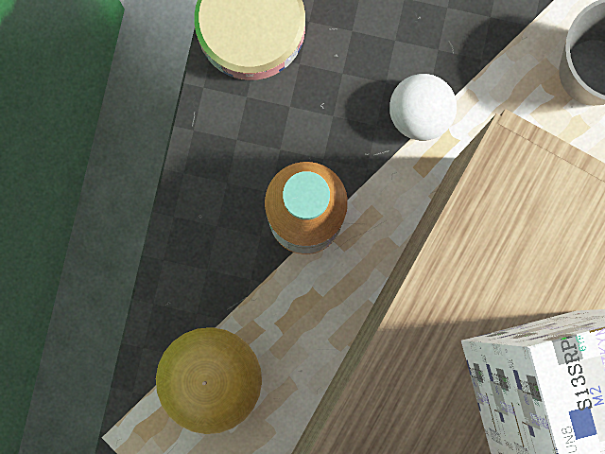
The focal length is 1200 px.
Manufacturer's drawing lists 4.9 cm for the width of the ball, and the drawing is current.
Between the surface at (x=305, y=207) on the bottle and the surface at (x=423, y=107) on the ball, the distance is 17 cm.
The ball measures 4.9 cm across.
